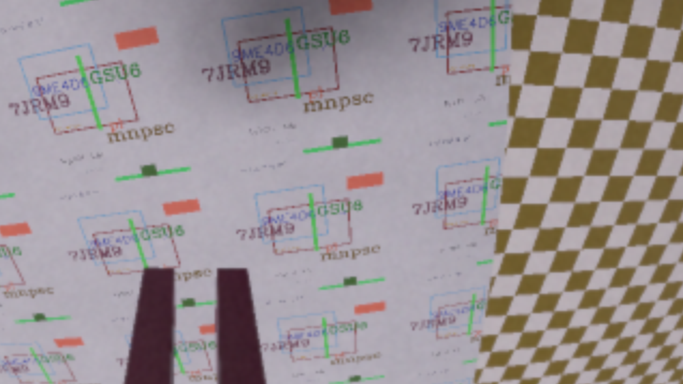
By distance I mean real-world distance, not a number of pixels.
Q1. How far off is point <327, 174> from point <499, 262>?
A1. 7.9 centimeters

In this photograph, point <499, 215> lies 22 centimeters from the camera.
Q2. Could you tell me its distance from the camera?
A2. 22 centimeters

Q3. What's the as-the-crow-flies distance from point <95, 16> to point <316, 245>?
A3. 10.4 centimeters

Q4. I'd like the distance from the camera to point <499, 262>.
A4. 23.4 centimeters

